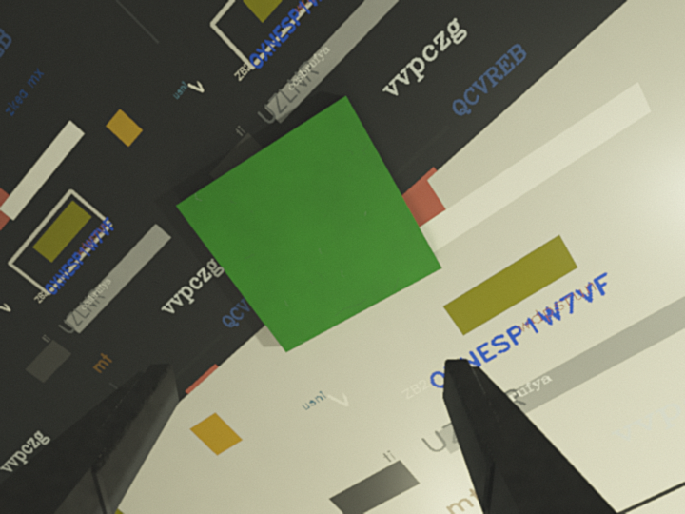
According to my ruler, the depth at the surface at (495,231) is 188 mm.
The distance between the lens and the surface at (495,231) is 188 mm.
